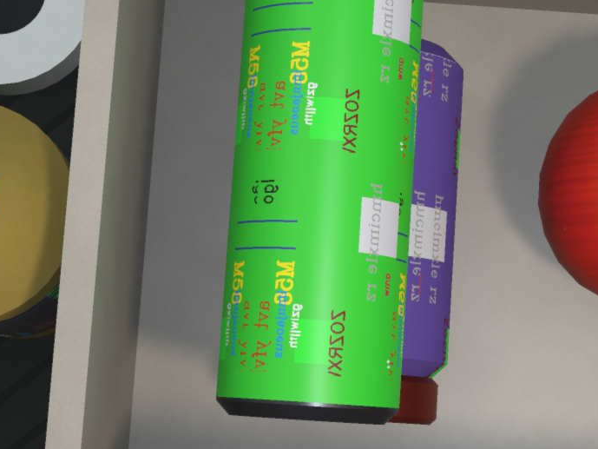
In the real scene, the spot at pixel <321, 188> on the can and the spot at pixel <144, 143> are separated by 11.1 cm, point to point.
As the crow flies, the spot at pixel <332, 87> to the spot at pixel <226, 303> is 6.9 cm.
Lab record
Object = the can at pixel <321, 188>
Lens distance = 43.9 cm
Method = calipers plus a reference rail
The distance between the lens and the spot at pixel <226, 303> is 45.3 cm.
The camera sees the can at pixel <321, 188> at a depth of 43.9 cm.
